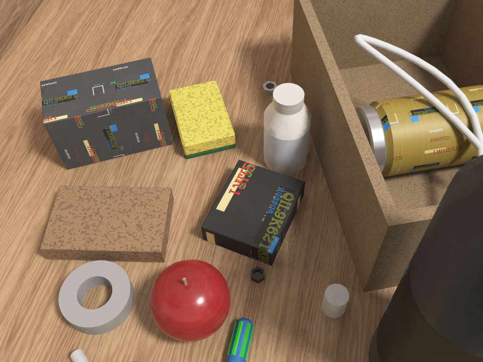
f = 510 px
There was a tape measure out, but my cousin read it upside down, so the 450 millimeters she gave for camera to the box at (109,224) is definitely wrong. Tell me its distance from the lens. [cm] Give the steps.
Physical size ≈ 11.9 cm
Opposite edges: (48, 221), (169, 225)
Apparent size = sqrt((169 - 48)^2 + (225 - 221)^2) = 121 px
Distance = focal length * physical size / apparent size = 510 * 11.9 / 121 = 50.2 cm
